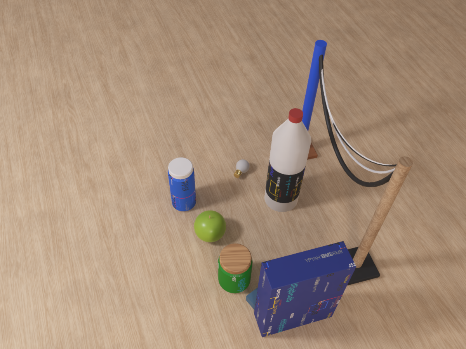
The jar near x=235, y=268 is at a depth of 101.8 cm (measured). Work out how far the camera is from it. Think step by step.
Distance = 101.8 cm (as stated)
So the depth is 101.8 cm.
